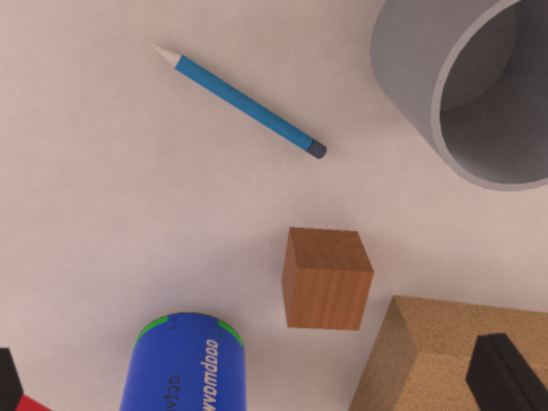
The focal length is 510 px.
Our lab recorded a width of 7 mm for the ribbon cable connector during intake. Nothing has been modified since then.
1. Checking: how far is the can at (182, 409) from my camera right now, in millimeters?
256
